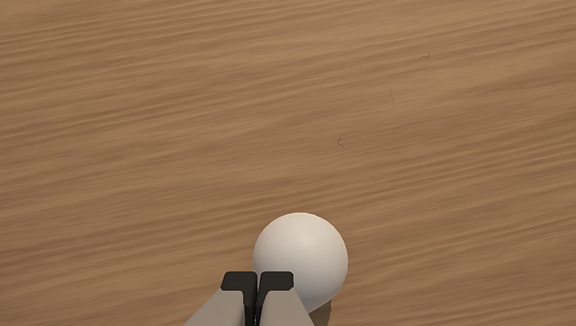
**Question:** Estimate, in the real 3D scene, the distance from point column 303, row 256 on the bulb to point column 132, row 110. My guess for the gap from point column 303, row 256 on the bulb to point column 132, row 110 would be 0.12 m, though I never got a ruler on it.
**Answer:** 0.087 m

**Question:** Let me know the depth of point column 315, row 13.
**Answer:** 0.172 m

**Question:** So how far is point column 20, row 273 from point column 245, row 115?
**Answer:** 0.101 m

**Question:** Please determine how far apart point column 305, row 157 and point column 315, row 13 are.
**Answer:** 0.056 m

